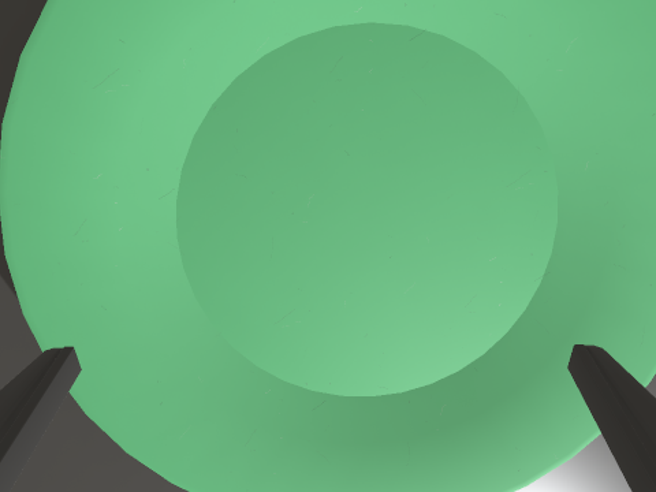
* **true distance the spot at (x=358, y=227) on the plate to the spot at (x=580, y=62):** 10.2 centimeters
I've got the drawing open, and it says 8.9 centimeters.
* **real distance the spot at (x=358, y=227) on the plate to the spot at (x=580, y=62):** 8.9 centimeters
